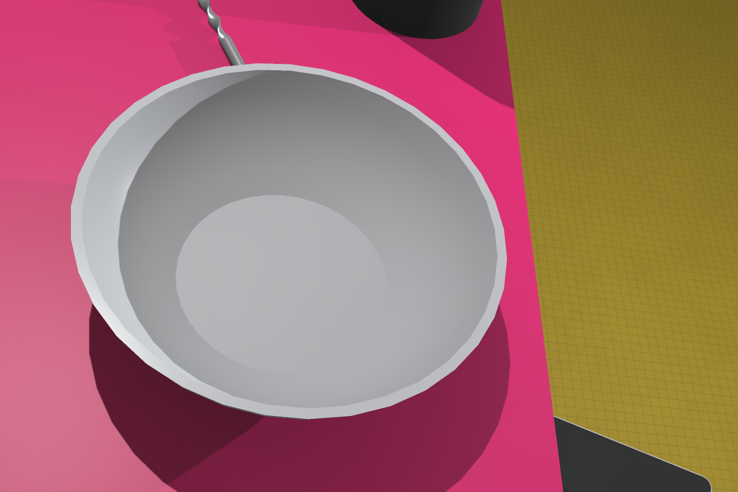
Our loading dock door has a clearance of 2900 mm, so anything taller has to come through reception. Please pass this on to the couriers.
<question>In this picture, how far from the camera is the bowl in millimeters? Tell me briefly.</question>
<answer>The depth is 311 mm.</answer>
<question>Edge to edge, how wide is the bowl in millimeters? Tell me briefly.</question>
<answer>It's about 126 mm across.</answer>
